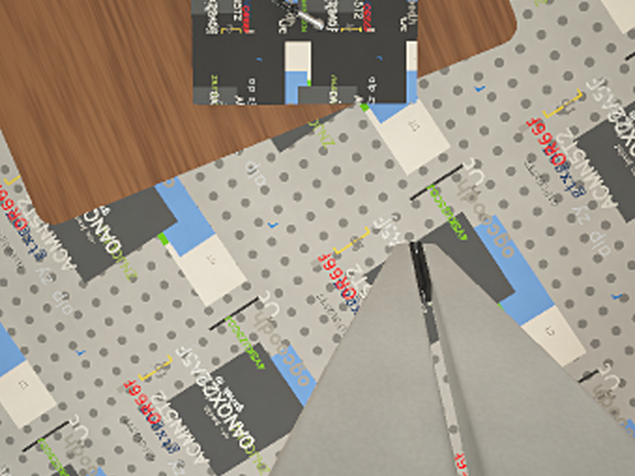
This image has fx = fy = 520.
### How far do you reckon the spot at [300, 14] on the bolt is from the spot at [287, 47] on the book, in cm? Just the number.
2.7

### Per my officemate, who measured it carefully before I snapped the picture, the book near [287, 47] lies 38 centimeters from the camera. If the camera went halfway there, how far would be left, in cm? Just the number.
19

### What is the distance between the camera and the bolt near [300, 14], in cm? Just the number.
36.6

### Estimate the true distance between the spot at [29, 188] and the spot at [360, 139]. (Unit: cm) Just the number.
27.7

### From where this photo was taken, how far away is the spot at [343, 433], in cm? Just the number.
7.4

